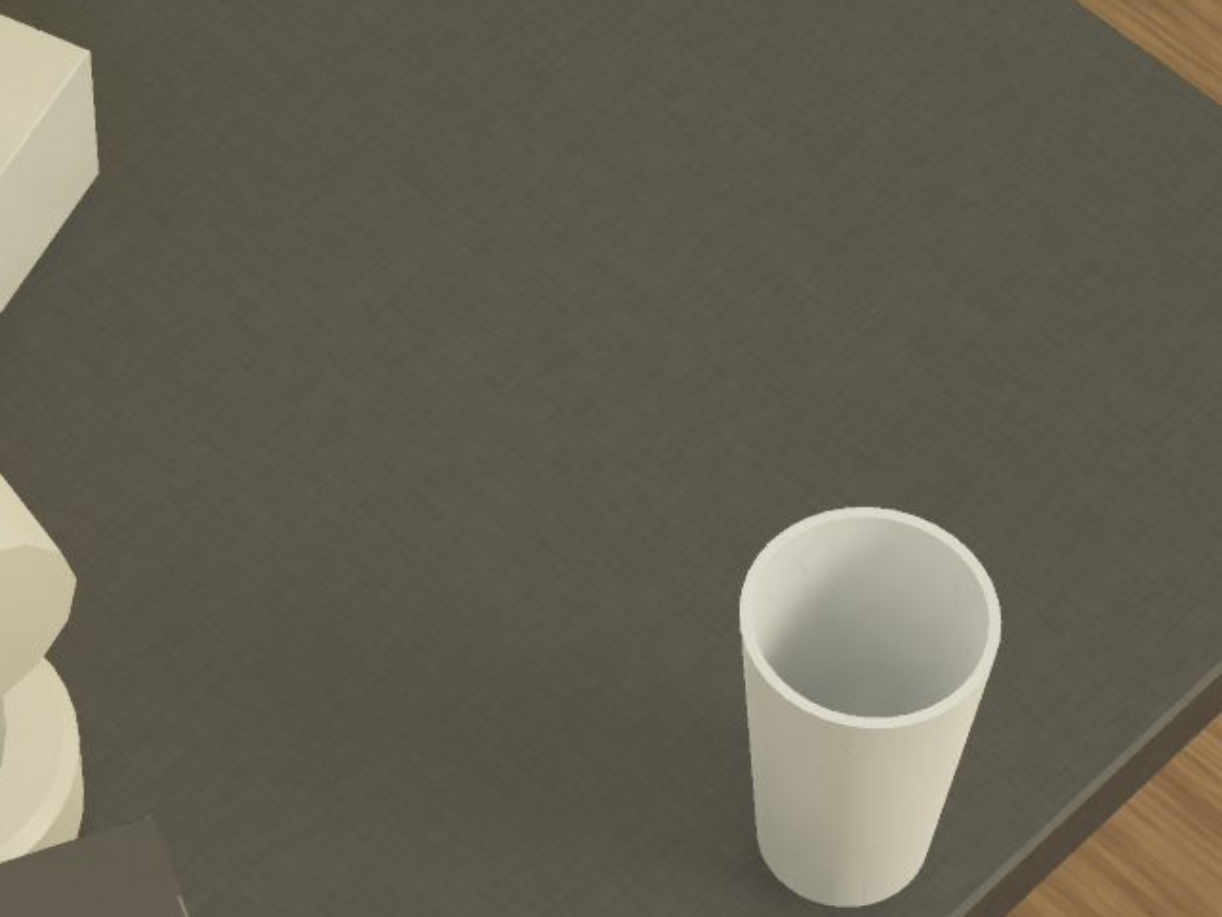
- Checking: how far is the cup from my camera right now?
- 4.6 feet
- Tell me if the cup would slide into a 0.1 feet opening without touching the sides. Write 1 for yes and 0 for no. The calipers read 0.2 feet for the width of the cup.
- 0
